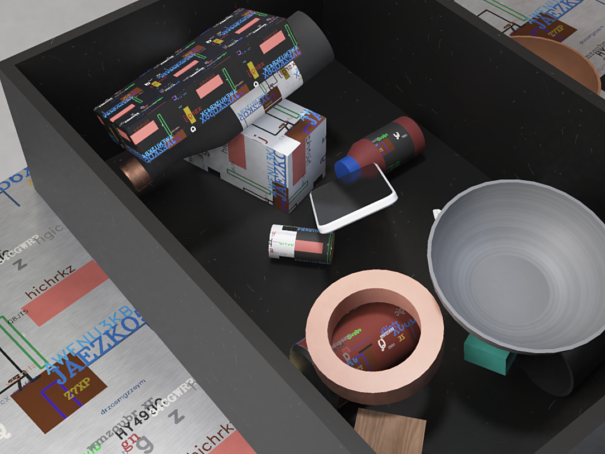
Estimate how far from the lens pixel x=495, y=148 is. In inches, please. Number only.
38.7
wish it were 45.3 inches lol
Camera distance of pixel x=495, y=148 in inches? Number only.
38.7
